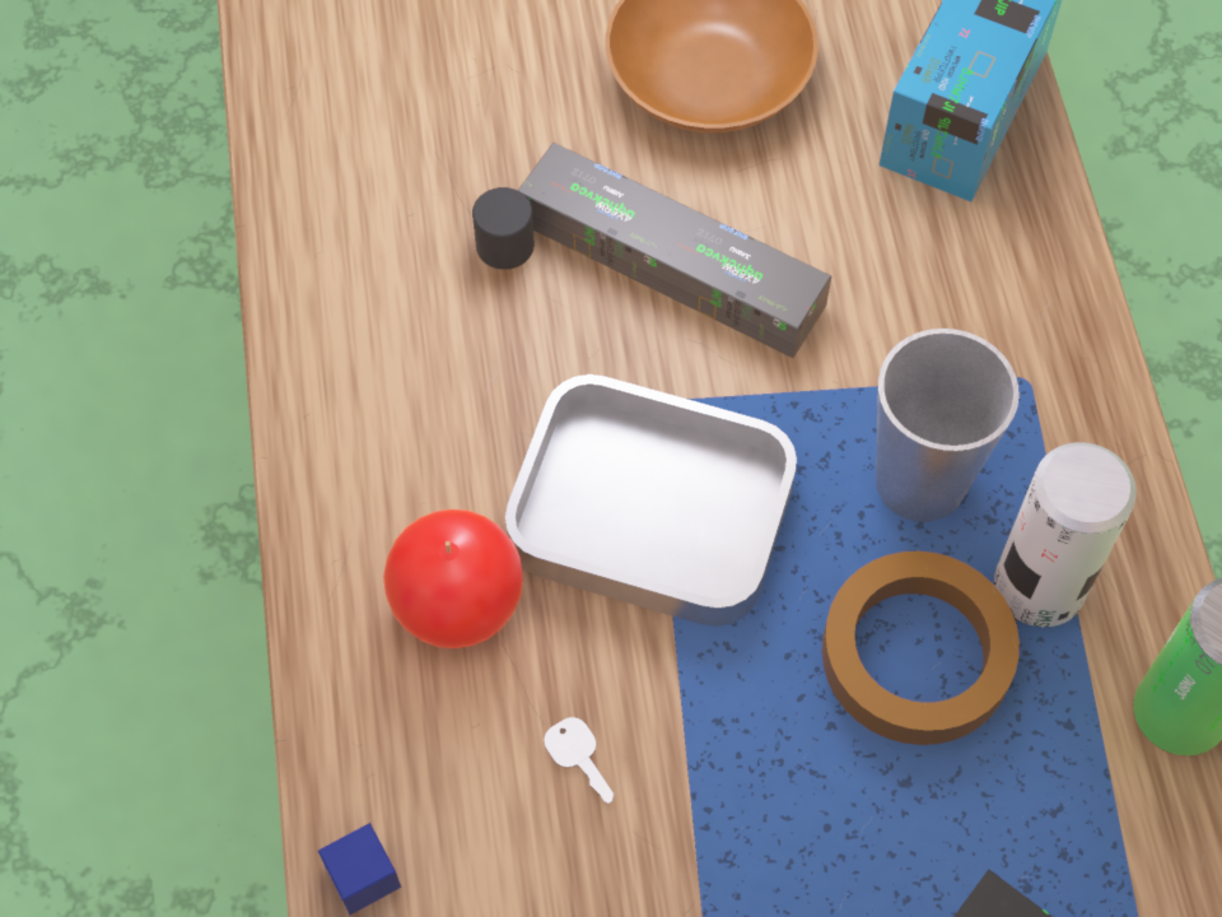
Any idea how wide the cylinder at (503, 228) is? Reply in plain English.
Somewhere near 3.7 centimetres.

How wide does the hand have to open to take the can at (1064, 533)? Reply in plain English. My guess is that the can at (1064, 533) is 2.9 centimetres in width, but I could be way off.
About 5.1 centimetres.

